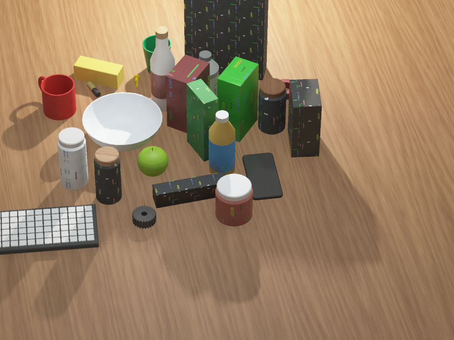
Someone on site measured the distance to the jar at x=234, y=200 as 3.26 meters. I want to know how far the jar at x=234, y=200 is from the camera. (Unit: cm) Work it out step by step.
Distance = 326.0 cm (from the question)
There's nothing to calculate: the depth is 326.0 cm.
